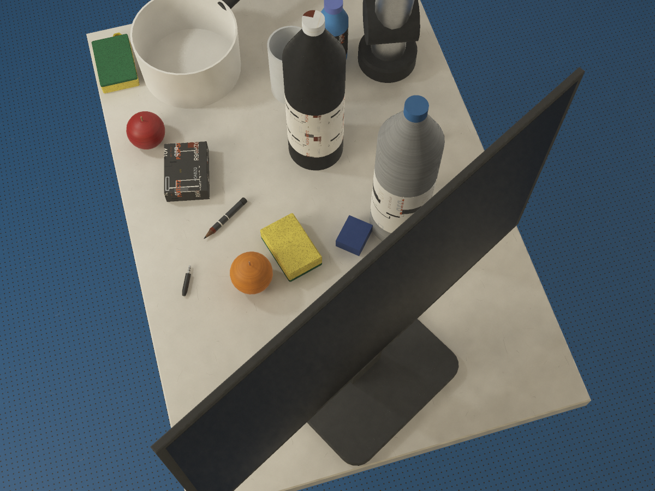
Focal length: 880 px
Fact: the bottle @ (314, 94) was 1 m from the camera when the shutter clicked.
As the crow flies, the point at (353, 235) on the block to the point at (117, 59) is 0.417 m.
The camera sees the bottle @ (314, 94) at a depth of 1 m.
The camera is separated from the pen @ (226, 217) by 1.117 m.
